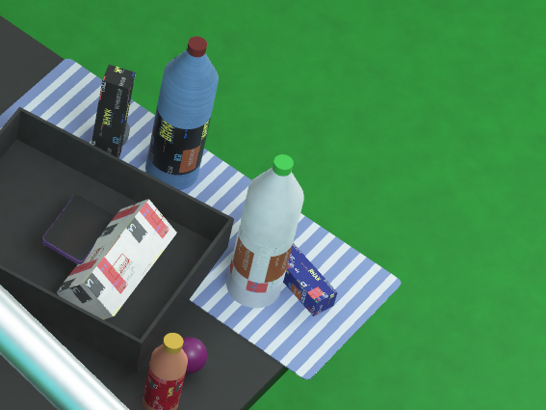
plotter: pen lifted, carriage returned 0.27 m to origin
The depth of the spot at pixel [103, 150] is 5.24 m.
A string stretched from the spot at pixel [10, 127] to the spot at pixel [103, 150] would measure 0.16 m.
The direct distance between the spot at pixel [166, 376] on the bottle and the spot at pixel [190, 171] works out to 0.46 m.
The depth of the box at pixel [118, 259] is 5.04 m.
